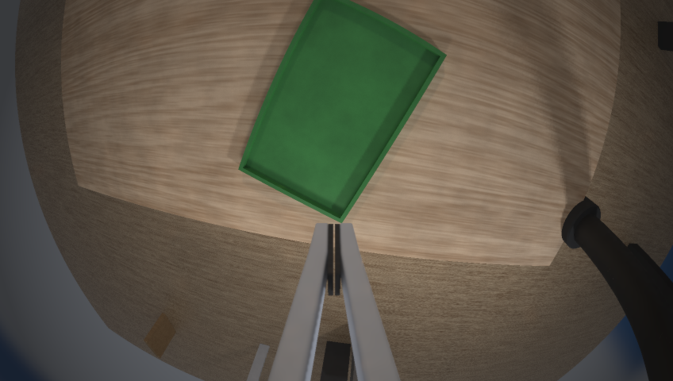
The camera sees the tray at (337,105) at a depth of 272 mm.
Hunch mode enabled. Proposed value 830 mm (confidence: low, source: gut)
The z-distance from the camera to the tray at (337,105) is 272 mm.
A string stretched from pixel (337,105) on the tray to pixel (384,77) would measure 61 mm.
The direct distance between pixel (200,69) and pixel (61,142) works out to 2673 mm.
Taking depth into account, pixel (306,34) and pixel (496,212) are 336 mm apart.
